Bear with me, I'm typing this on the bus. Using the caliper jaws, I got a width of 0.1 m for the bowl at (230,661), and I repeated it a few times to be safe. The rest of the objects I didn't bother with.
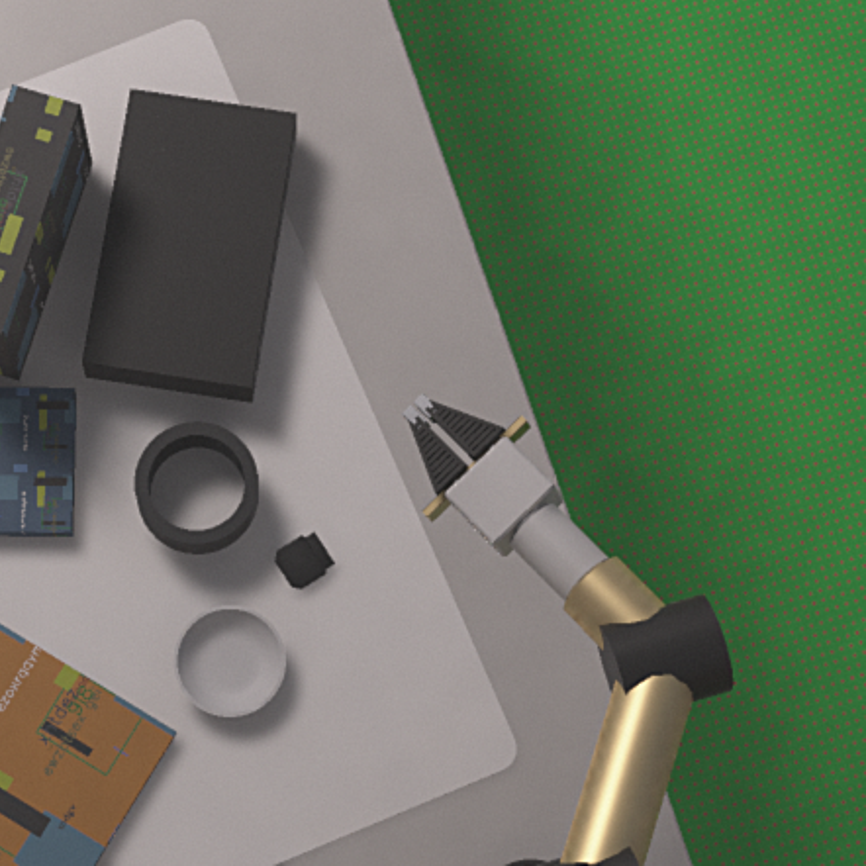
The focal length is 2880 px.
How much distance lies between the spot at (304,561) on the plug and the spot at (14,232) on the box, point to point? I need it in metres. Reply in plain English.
I get 0.41 m.
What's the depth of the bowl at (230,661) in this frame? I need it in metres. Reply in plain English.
Depth: 2.63 m.
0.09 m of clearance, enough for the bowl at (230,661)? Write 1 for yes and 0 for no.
0
